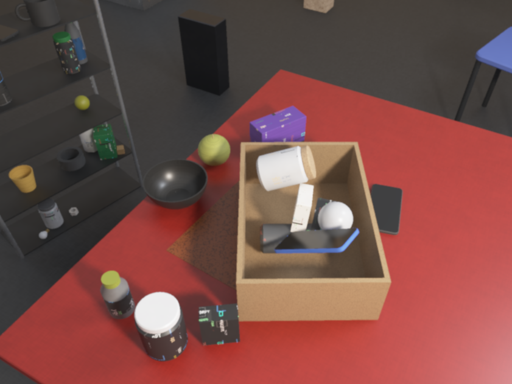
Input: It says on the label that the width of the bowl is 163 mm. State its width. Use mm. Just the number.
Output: 163
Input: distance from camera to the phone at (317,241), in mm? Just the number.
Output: 968
